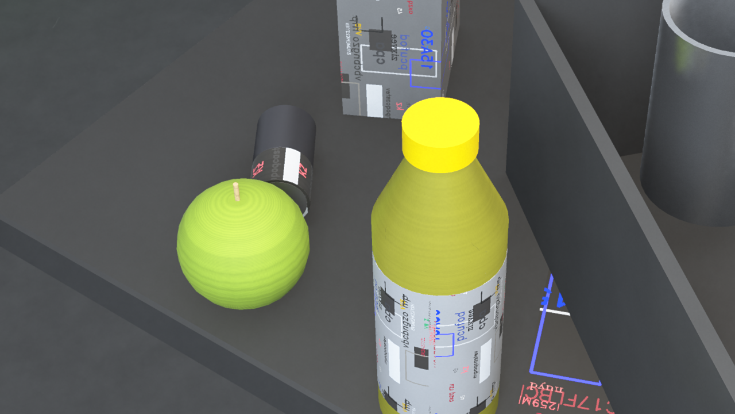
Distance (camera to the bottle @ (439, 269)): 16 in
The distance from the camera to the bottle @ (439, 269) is 16 in.
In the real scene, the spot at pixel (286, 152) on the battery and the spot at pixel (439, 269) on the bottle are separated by 5.9 in, point to point.
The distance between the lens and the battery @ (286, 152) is 21.3 in.
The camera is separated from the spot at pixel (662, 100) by 17.9 in.
